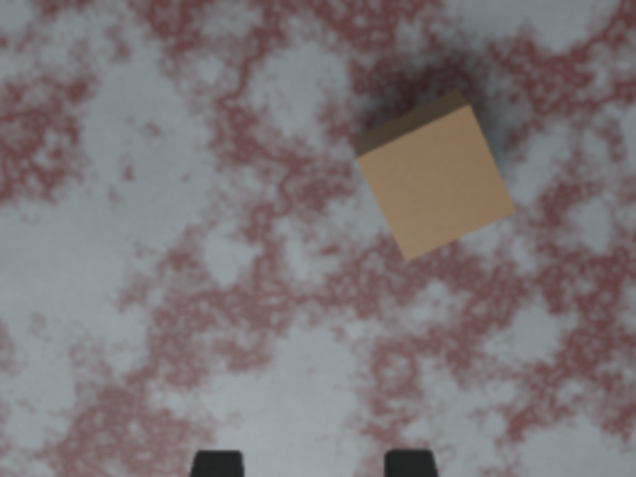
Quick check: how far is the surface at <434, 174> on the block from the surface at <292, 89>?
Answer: 6.9 cm.
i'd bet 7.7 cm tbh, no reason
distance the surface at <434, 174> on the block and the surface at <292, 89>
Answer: 6.9 cm.
